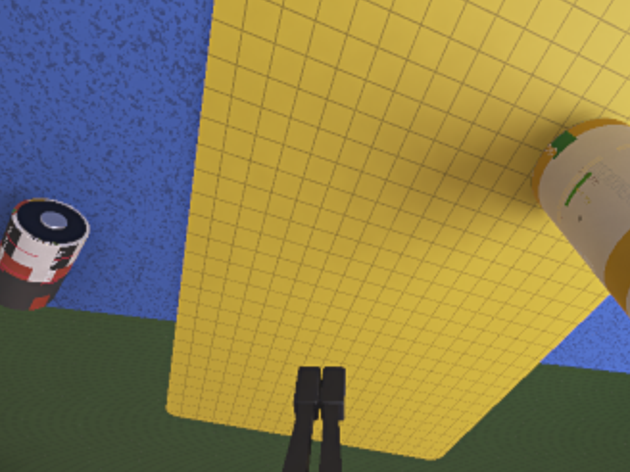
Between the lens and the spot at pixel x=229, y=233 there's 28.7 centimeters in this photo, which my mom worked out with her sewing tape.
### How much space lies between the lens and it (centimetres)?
28.7 centimeters

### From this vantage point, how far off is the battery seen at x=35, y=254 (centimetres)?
Approx. 26.2 centimeters

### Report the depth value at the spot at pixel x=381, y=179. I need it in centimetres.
Approx. 25.3 centimeters

